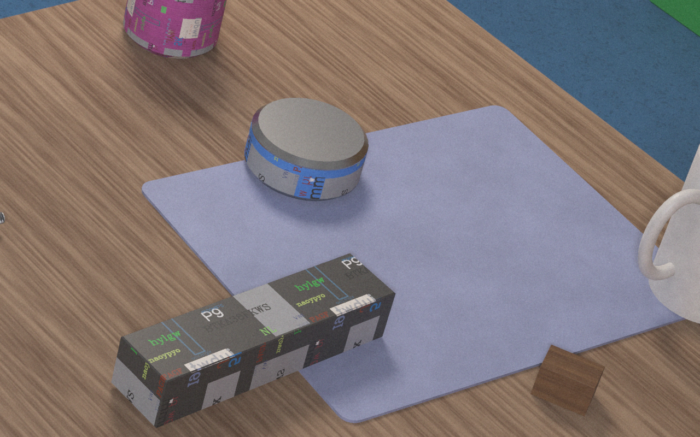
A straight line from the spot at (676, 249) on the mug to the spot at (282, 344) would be 0.32 m long.
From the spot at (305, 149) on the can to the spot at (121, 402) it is 0.28 m.
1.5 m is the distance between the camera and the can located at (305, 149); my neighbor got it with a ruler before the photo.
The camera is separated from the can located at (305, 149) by 1.5 m.
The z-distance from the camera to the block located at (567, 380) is 1.39 m.
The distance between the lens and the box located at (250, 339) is 1.32 m.
